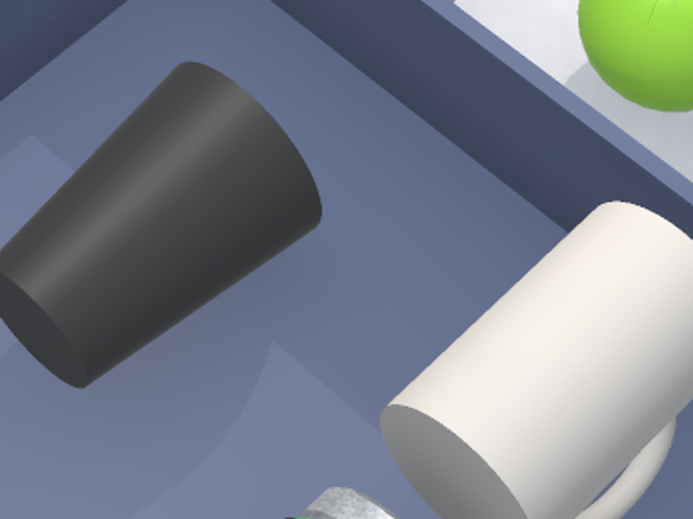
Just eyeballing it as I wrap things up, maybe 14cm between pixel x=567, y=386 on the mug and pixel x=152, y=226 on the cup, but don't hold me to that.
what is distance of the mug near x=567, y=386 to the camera 68cm
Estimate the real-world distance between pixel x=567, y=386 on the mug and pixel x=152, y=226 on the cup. 16cm
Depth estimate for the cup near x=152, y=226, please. 74cm
